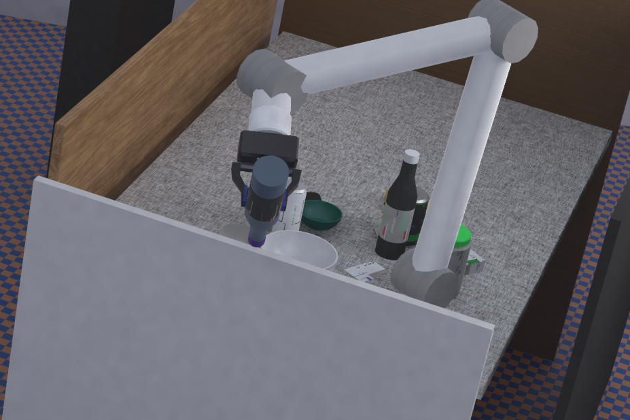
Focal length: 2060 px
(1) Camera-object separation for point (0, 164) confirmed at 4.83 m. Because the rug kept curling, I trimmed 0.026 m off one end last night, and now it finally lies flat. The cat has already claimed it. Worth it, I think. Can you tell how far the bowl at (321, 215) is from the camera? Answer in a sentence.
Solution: That's 3.67 m.
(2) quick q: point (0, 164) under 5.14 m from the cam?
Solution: Yes.
